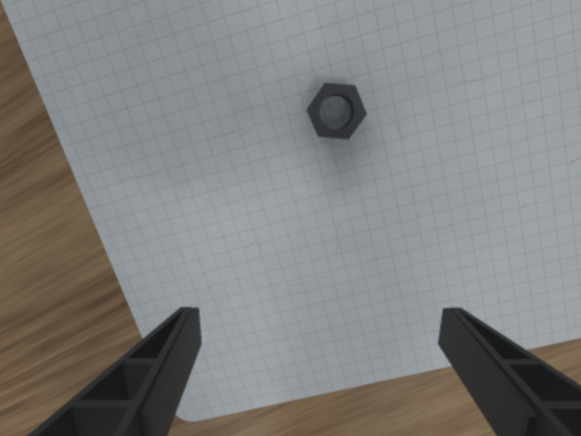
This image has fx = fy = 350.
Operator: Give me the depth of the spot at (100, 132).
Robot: 19 cm
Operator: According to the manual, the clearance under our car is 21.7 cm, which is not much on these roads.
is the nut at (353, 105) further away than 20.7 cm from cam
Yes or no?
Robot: No
